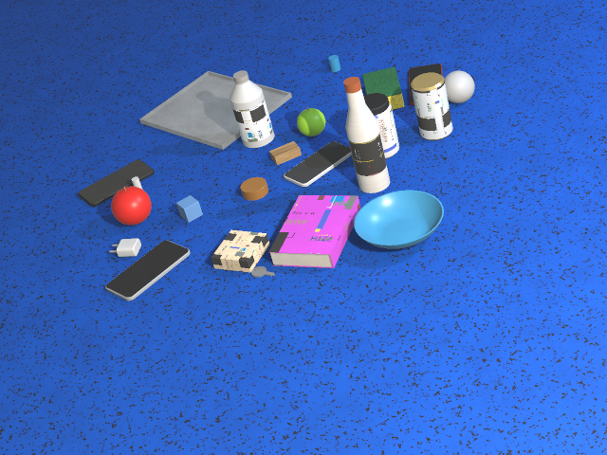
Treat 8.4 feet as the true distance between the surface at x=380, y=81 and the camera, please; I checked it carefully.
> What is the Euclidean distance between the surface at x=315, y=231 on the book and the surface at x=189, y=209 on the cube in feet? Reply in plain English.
I get 1 foot.
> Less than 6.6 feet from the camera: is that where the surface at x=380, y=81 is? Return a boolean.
false
